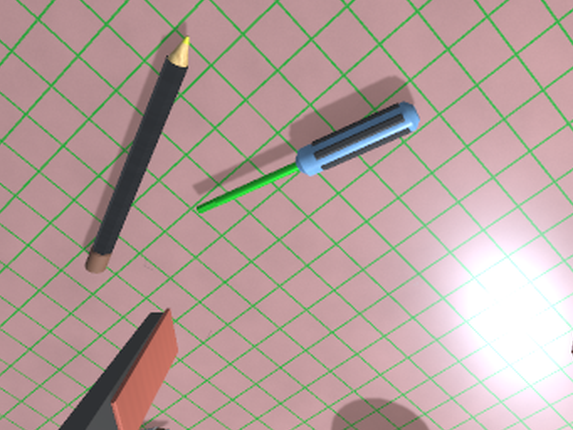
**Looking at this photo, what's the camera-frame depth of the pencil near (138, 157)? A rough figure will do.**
The distance from the camera to the pencil near (138, 157) is 22 centimetres.

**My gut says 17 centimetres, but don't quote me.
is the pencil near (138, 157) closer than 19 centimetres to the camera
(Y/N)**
N.

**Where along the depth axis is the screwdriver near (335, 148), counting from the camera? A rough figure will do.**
The depth at the screwdriver near (335, 148) is 20 centimetres.

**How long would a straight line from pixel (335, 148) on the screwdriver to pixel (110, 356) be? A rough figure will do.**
The Euclidean distance from pixel (335, 148) on the screwdriver to pixel (110, 356) measures 19 centimetres.

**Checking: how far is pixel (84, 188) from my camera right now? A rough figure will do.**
The camera sees pixel (84, 188) at a depth of 25 centimetres.

